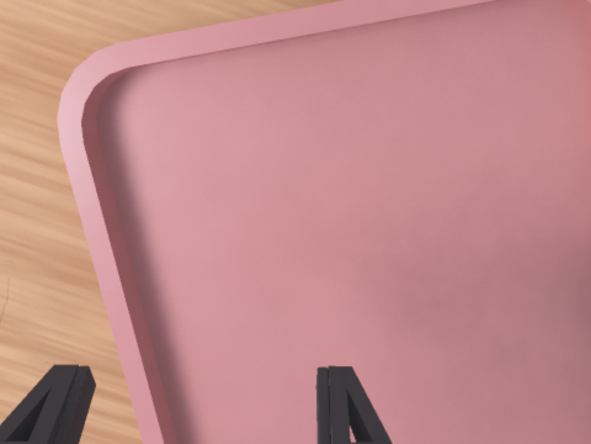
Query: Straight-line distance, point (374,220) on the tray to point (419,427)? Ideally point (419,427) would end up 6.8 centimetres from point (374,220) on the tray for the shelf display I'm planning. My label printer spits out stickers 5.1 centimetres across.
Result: 8.2 centimetres
